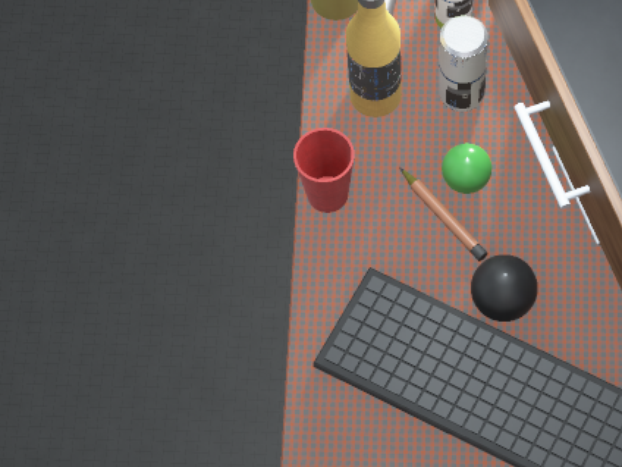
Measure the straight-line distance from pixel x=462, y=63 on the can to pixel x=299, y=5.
roughly 121 centimetres
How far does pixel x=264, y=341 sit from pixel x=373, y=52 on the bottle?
Straight line: 102 centimetres.
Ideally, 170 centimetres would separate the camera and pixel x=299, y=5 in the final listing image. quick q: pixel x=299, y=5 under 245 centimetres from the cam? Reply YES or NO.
NO.
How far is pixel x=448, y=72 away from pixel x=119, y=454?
107 centimetres or so.
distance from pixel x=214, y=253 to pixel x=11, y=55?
About 50 centimetres, straight-line.
